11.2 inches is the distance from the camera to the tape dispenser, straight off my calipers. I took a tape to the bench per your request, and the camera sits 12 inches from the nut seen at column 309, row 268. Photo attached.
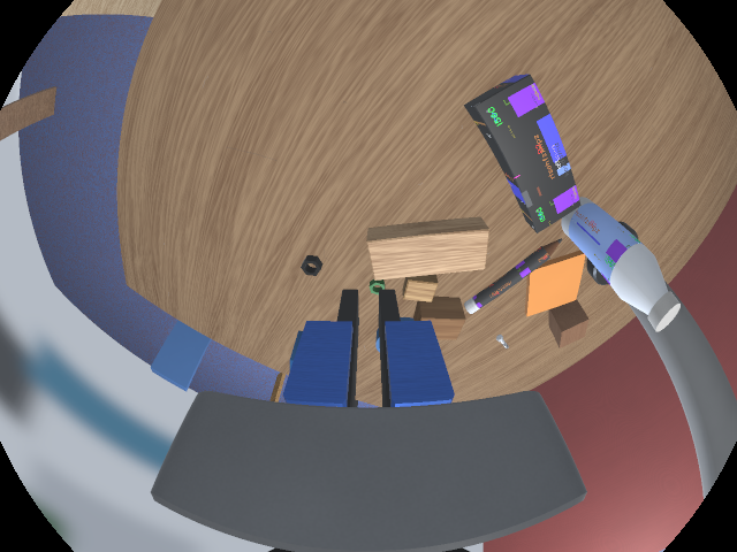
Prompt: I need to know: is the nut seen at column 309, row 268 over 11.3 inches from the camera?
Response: yes

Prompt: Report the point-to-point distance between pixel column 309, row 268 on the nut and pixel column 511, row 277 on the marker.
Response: I get 10 inches.

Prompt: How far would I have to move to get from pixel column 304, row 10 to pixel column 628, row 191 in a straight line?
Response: 16.9 inches

